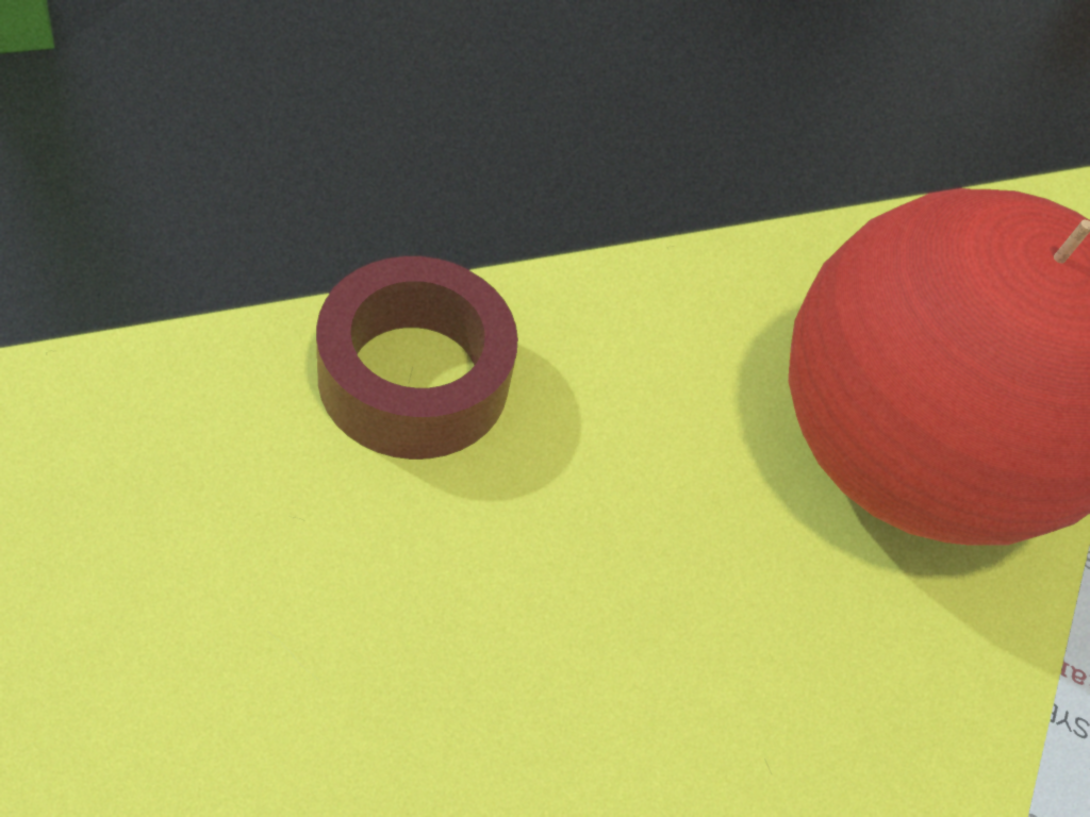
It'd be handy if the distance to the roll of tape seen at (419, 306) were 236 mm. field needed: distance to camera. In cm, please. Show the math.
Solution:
Real size ≈ 4.6 cm
Opposite edges: (317, 357), (515, 357)
Size in pixels = 515 - 317 = 198 px
Focal length ≈ 1080 px
Depth = focal length * real size / size in pixels = 1080 * 4.6 / 198 = 25.1 cm
